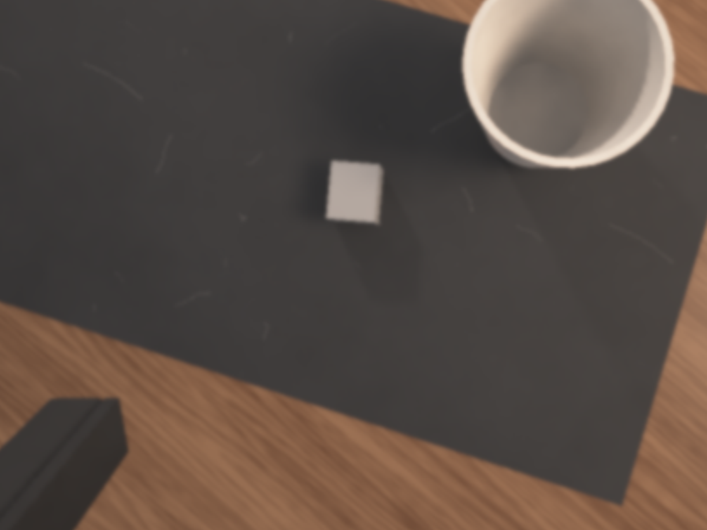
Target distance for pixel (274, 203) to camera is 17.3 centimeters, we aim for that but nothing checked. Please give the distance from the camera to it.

About 33.3 centimeters

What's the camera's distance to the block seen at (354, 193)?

About 30.8 centimeters

